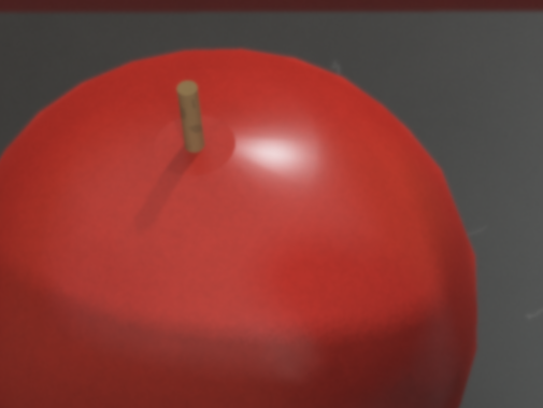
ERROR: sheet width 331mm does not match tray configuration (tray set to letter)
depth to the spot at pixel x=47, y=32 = 374mm.
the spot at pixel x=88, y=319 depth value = 258mm.
